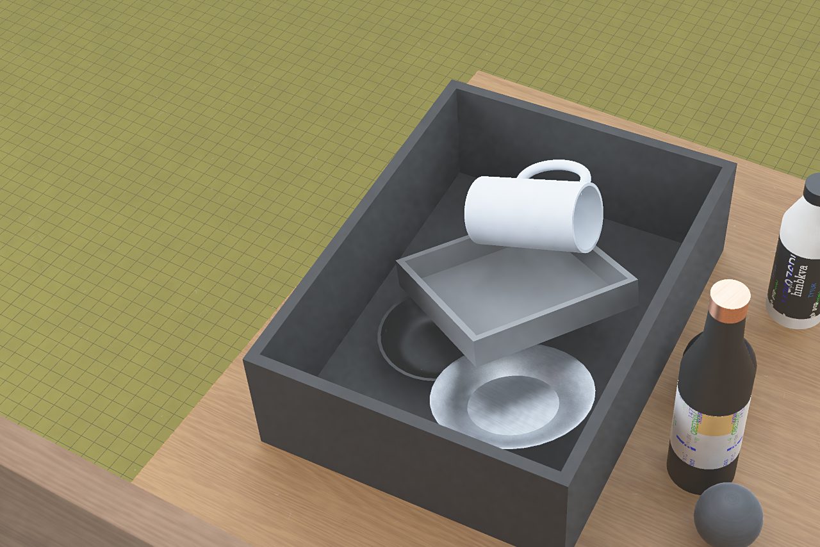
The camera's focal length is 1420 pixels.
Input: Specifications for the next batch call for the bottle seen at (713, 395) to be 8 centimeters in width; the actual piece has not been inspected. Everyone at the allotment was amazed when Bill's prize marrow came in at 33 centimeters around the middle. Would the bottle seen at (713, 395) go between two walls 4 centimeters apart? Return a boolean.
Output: false
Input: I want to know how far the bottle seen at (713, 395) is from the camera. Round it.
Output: about 113 centimeters
